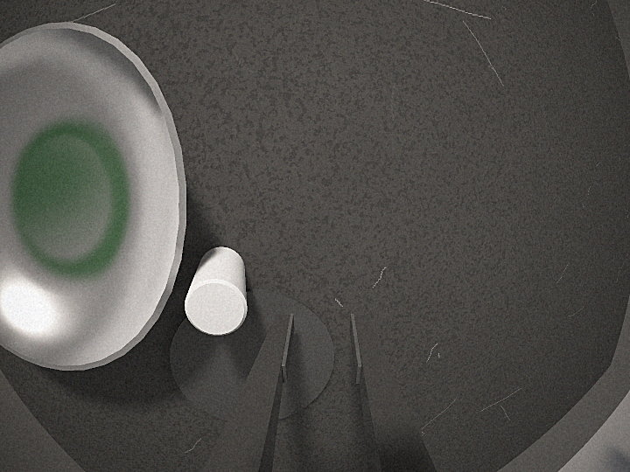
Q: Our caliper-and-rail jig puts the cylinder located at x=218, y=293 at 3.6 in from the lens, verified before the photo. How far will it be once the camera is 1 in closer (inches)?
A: 2.6
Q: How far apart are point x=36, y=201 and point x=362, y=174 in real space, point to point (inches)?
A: 6.1
